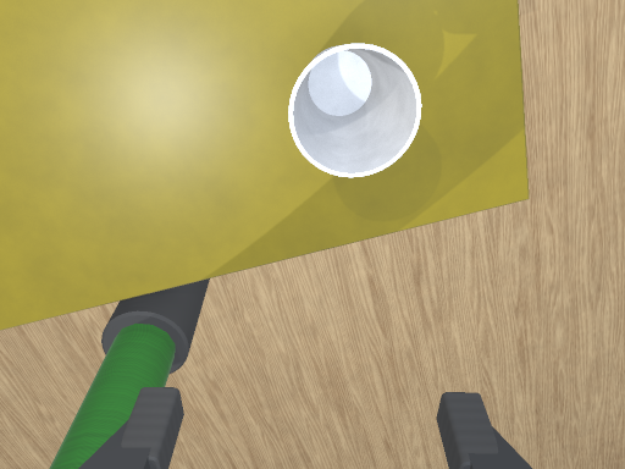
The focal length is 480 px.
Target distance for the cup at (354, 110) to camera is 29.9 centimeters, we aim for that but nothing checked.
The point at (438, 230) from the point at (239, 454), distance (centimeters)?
I get 125.1 centimeters.
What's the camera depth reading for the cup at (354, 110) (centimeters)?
Its depth is about 40.9 centimeters.
